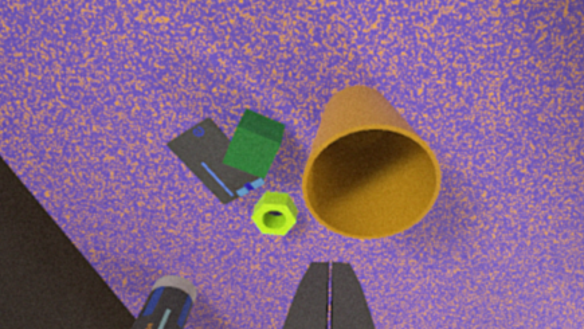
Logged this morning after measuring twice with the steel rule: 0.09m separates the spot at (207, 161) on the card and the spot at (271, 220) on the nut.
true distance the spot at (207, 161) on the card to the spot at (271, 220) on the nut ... 0.09m
